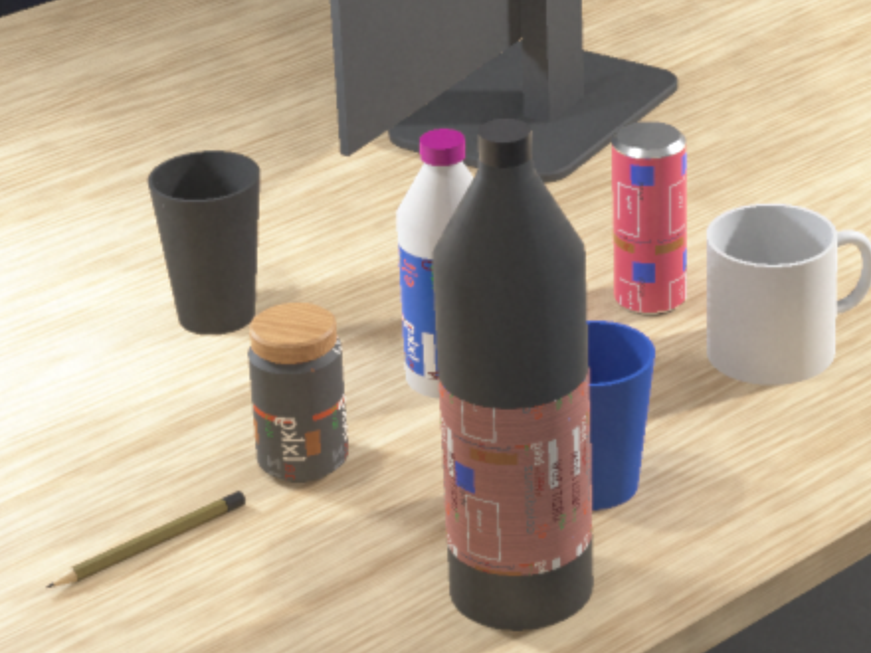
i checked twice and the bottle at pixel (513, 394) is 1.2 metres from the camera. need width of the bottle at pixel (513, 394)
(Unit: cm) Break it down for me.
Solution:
Distance from the camera = 120.0 cm (from the question)
Opposite edges: (438, 377), (586, 372)
Size in pixels = sqrt((586 - 438)^2 + (377 - 372)^2) = 148 px
Focal length ≈ 2650 px
True size = distance from the camera * size in pixels / focal length = 120.0 * 148 / 2650 = 6.7 cm
